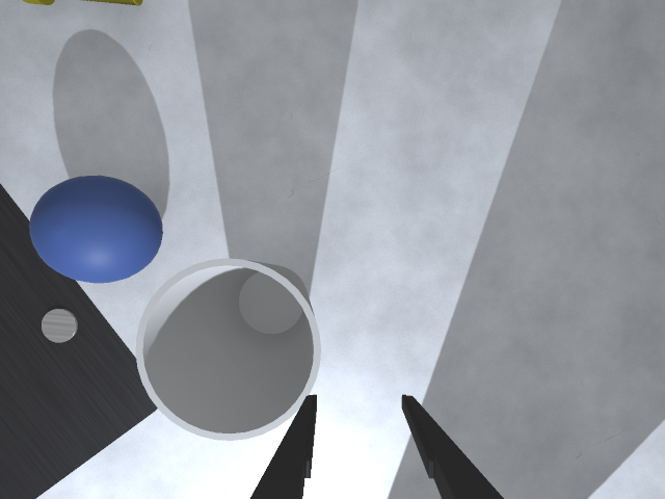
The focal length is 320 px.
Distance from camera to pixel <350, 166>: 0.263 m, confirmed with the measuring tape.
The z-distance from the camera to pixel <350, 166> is 0.263 m.
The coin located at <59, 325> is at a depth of 0.261 m.
